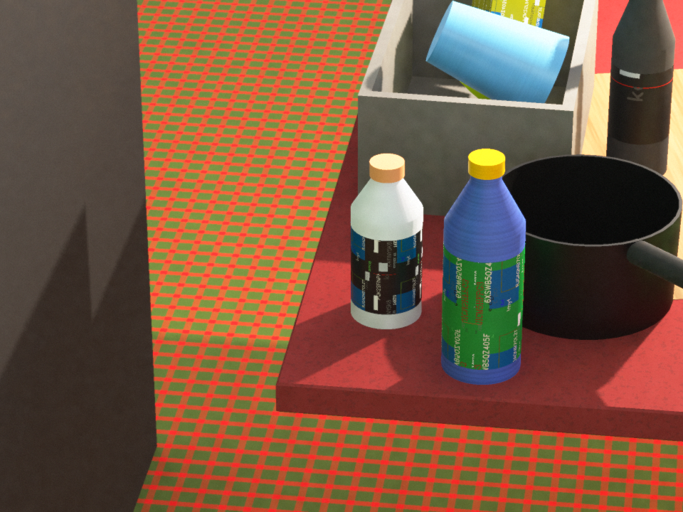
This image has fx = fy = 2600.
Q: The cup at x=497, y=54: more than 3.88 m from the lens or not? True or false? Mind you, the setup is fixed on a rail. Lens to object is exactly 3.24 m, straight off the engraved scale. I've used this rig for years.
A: false
